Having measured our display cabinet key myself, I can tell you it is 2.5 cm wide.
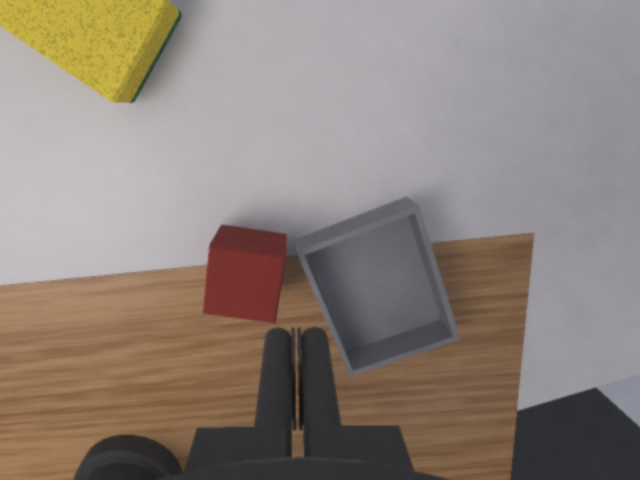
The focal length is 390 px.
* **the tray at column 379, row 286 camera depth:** 29.7 cm
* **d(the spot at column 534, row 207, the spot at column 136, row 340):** 31.5 cm
